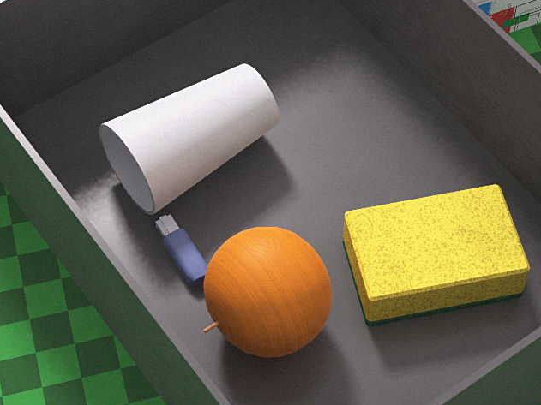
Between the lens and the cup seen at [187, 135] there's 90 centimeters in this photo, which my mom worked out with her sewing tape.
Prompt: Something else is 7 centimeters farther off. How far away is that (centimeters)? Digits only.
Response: 97

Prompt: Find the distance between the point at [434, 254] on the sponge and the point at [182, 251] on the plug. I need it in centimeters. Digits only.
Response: 16.9

